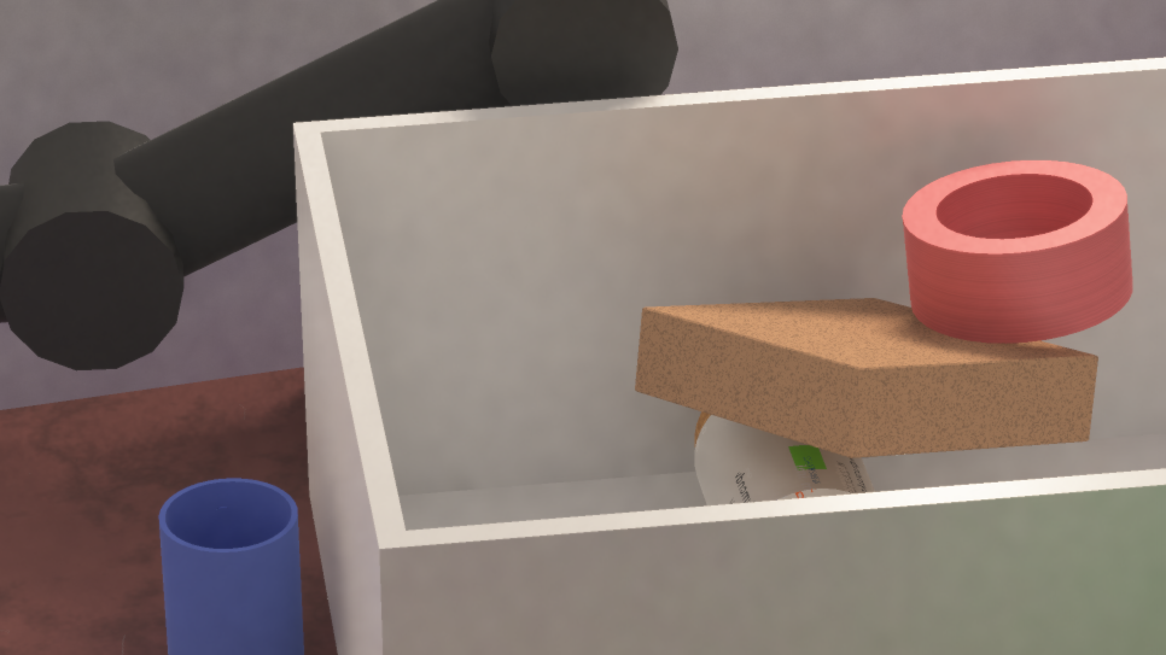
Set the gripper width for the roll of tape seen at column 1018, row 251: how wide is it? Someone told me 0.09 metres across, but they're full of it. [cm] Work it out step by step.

Depth: about 190.2 cm
Edges: (906, 259), (1129, 244)
Span in pixels = sqrt((1129 - 906)^2 + (259 - 244)^2) = 224 px
Focal length: about 3920 px
Physical span = depth * span in pixels / focal length = 190.2 * 224 / 3920 = 10.9 cm
